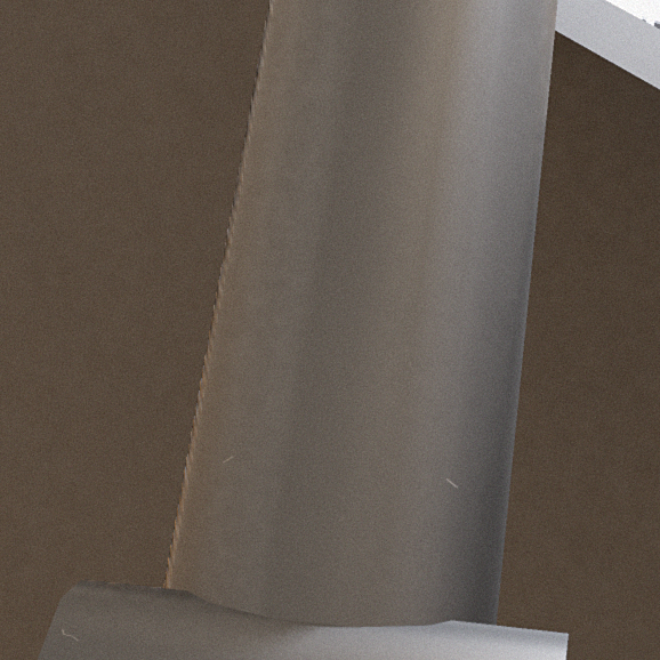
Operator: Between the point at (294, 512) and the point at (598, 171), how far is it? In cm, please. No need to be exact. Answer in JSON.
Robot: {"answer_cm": 18}
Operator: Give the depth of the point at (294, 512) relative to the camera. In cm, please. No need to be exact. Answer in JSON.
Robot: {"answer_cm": 43}
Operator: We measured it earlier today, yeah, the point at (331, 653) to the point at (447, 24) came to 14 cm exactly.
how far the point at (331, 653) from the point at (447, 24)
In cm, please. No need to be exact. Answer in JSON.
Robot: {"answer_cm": 14}
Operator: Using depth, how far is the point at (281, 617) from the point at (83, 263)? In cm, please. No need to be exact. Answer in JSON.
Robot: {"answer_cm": 40}
